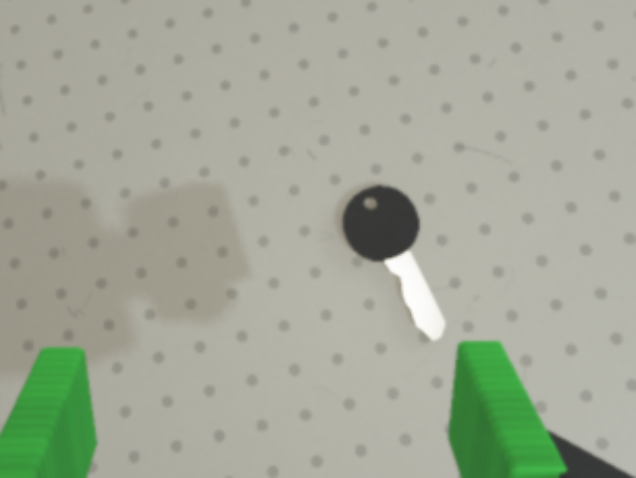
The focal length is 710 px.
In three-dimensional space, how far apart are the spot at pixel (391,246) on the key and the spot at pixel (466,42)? around 7.2 cm
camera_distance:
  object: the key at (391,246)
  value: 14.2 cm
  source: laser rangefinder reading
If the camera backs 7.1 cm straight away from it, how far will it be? 21.3 cm
